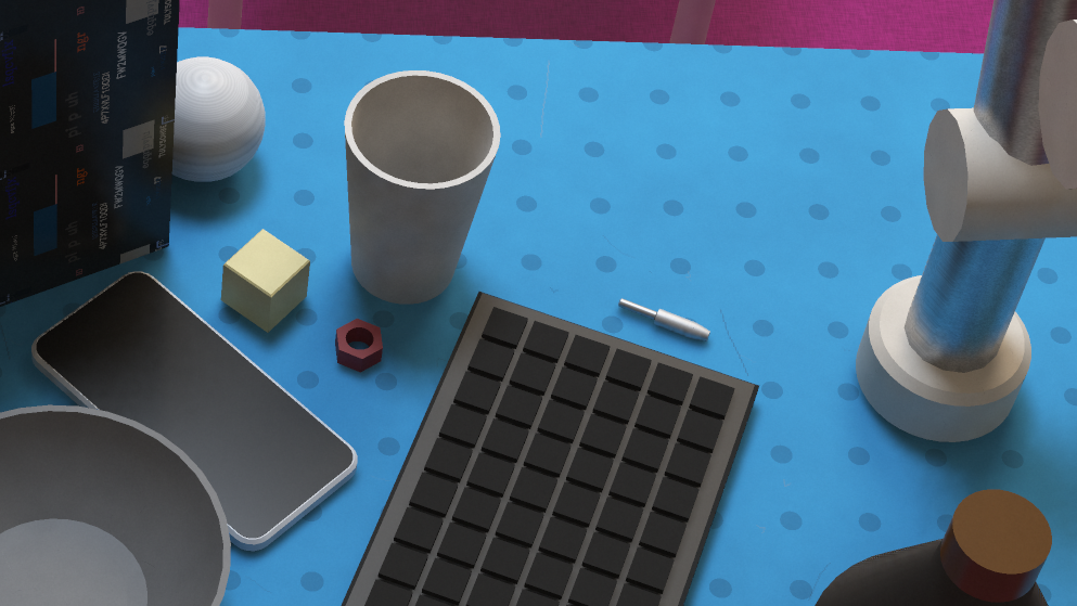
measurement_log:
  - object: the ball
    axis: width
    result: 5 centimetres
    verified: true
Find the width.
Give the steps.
Physical span ≈ 5.0 cm (as stated)
There's nothing to calculate: the width is 5.0 cm.
